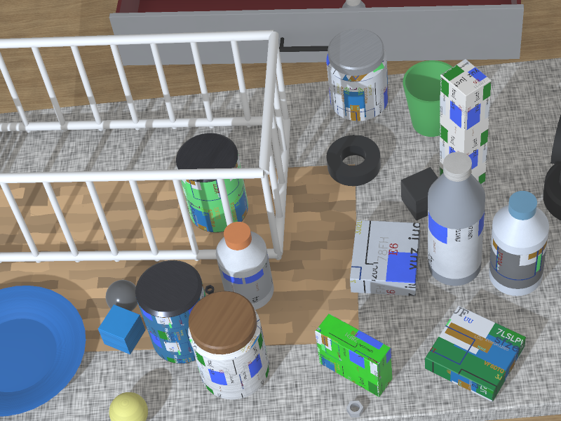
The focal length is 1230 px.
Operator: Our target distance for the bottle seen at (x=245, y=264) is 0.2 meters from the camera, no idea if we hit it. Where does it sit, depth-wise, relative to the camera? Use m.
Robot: 1.38 meters
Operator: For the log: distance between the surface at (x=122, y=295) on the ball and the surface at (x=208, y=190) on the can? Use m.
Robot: 0.16 meters
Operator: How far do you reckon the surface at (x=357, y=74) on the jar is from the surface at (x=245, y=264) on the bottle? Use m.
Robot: 0.31 meters
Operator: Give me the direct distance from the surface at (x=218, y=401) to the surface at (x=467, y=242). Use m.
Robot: 0.33 meters
